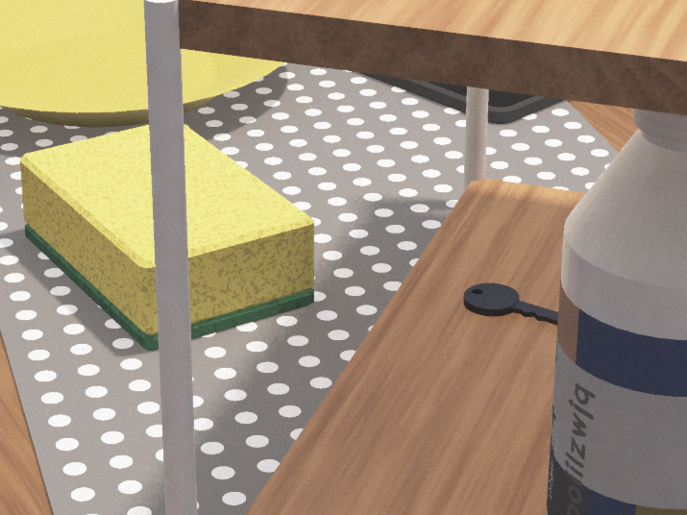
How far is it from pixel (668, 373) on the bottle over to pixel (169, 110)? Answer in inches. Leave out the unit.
5.9
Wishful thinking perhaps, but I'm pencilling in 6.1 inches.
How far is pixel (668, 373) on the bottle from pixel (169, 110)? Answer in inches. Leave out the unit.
5.9
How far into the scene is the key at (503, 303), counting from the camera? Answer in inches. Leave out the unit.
28.9
